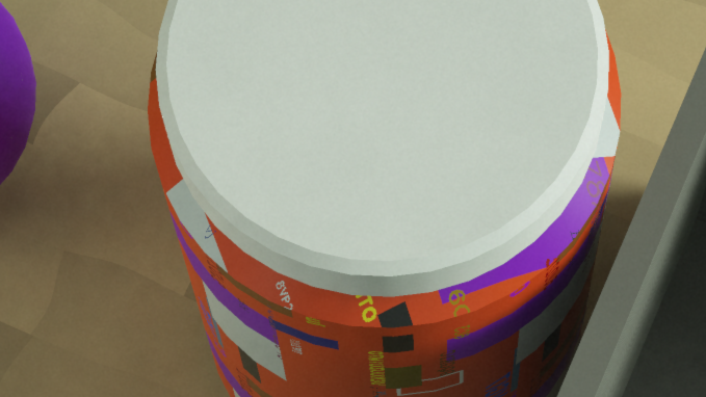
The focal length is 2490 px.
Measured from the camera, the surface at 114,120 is 57.4 cm away.
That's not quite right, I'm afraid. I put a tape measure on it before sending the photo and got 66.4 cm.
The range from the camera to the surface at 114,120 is 66.4 cm.
